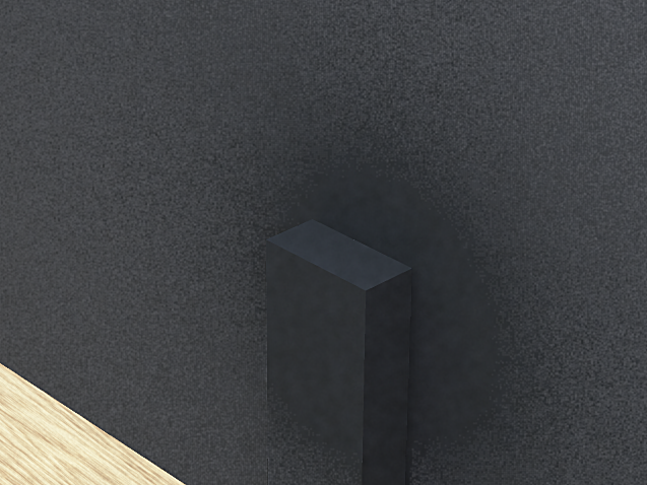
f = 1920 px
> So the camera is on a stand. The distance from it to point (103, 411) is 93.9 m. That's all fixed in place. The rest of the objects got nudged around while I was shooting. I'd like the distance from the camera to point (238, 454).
86.4 centimeters
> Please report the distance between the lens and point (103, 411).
That 93.9 m doesn't fit this picture. I'd estimate 93.9 centimeters.
